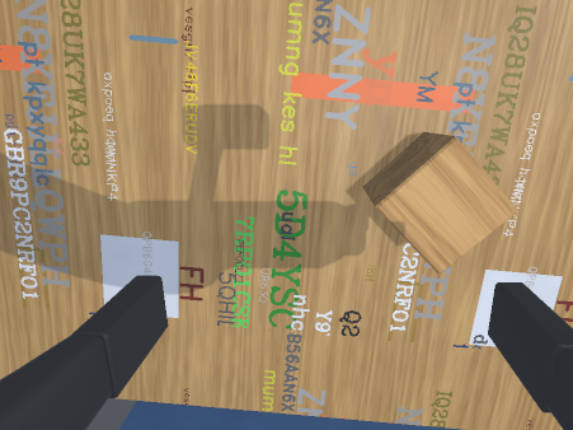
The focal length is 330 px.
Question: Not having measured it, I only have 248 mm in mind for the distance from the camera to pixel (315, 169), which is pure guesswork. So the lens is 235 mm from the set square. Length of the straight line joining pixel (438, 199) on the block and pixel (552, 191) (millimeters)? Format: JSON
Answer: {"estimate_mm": 110}

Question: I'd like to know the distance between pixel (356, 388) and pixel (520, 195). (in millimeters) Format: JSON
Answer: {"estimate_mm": 189}

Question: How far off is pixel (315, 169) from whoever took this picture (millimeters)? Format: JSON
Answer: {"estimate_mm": 222}

